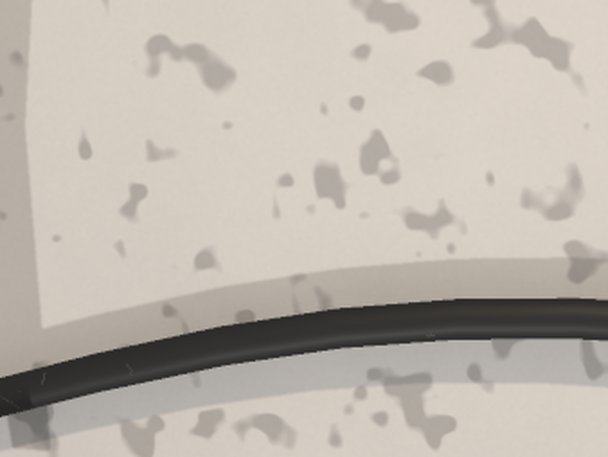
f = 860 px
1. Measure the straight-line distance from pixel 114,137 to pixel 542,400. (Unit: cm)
Approx. 7.6 centimeters
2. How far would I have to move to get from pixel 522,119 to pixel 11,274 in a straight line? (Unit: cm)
Approx. 8.3 centimeters
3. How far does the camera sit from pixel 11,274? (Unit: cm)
Approx. 14.1 centimeters
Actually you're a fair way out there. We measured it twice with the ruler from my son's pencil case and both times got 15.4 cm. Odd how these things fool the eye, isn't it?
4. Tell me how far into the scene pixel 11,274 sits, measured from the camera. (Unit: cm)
15.4 centimeters
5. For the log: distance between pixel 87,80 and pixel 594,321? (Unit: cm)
Approx. 9.2 centimeters
